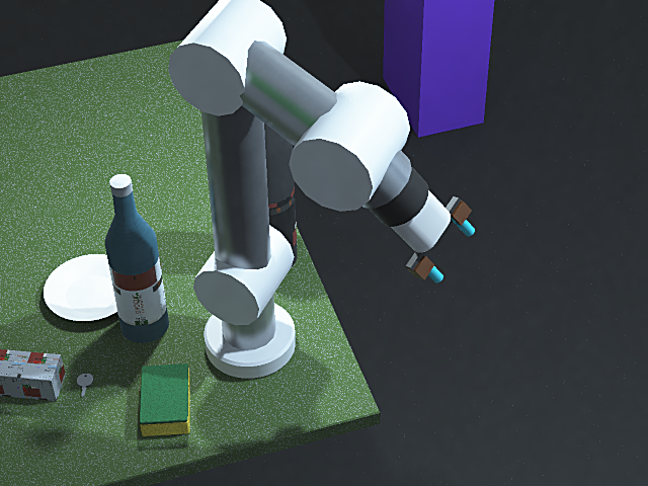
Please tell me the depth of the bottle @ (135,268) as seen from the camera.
186 cm
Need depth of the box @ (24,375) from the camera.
187 cm
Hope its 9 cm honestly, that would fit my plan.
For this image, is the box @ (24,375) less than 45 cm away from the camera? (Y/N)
N
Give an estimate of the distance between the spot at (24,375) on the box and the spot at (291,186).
49 cm
